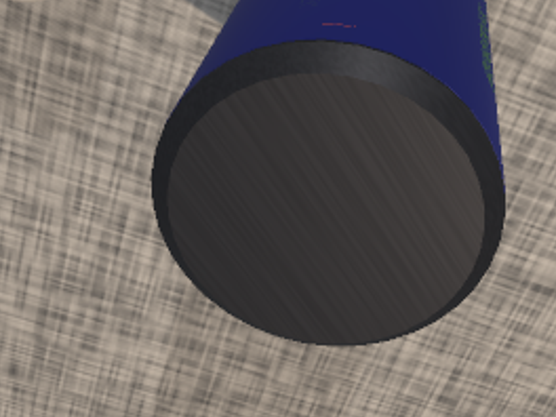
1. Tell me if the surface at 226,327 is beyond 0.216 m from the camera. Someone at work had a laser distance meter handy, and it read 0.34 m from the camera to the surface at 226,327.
yes
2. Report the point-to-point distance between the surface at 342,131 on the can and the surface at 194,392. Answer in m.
0.224
